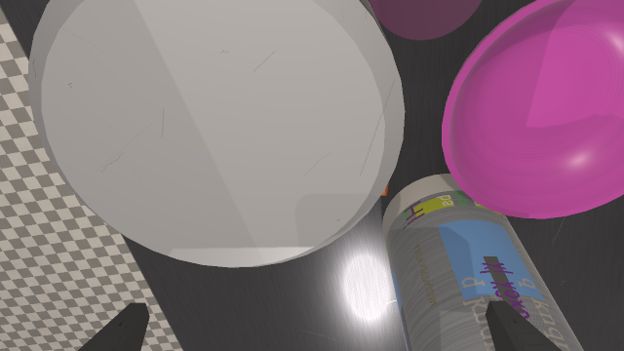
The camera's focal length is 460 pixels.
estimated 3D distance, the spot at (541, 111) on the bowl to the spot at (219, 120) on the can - 17.5 cm.
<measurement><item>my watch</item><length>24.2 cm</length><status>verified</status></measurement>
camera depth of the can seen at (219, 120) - 7.7 cm.
